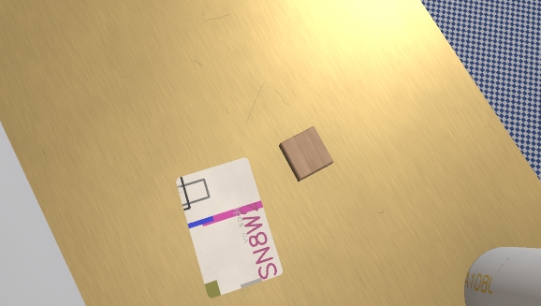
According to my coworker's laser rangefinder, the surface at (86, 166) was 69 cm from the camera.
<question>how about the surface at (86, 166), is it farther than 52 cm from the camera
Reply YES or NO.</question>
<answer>YES</answer>
